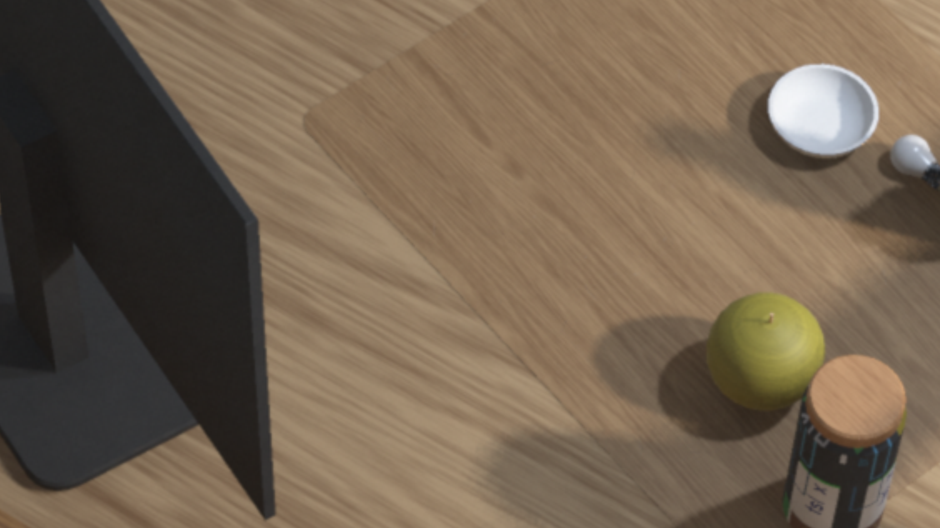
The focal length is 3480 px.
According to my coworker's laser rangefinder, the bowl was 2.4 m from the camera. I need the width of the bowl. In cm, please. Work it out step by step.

Distance from the camera = 240.0 cm (from the question)
Opposite edges: (770, 111), (877, 111)
Span in pixels = 877 - 770 = 107 px
Real span = distance from the camera * span in pixels / focal length = 240.0 * 107 / 3480 = 7.4 cm
